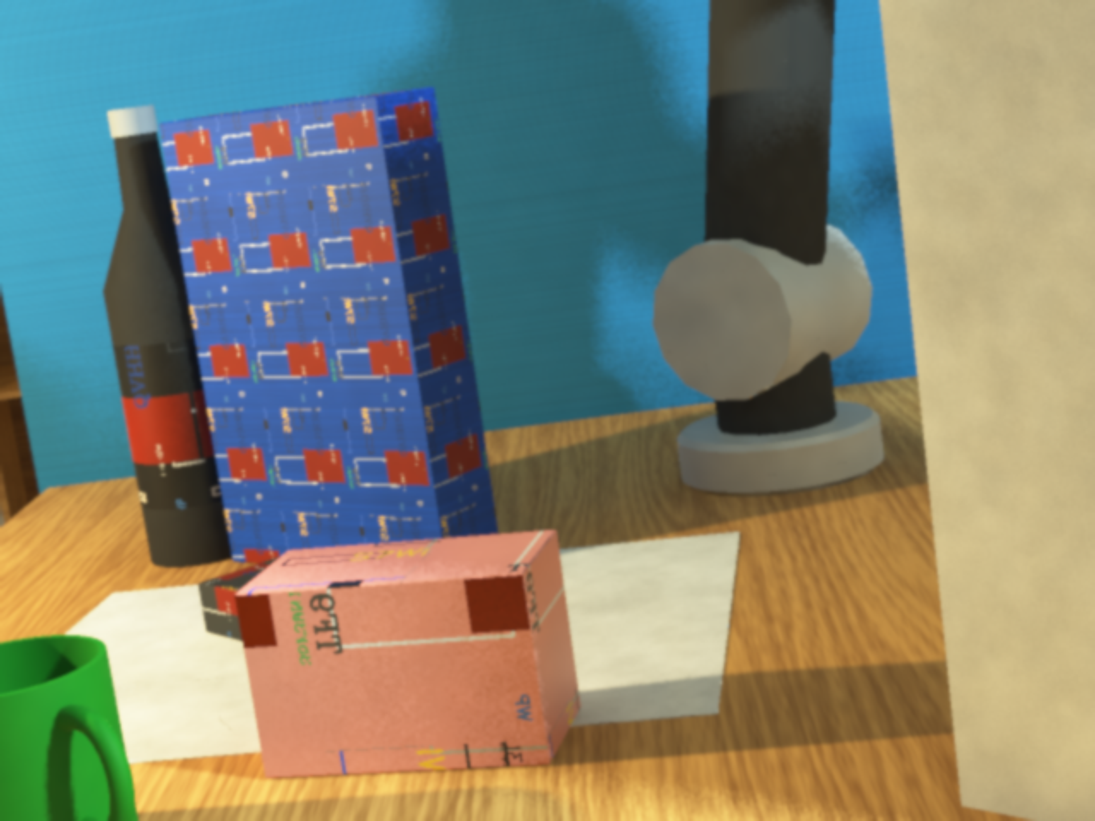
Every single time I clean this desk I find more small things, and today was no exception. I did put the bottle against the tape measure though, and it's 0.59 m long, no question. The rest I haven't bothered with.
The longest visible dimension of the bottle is 0.59 m.
